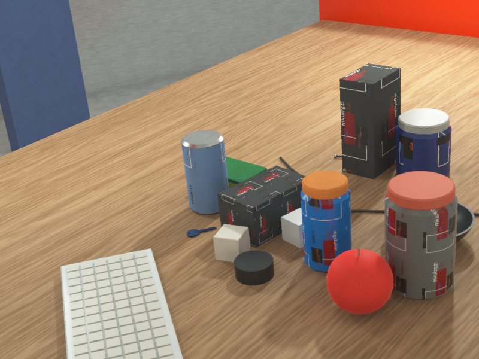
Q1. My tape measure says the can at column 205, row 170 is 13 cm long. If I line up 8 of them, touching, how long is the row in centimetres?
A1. 104

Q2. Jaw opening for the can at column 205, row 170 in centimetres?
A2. 6

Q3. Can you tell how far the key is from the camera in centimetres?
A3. 113

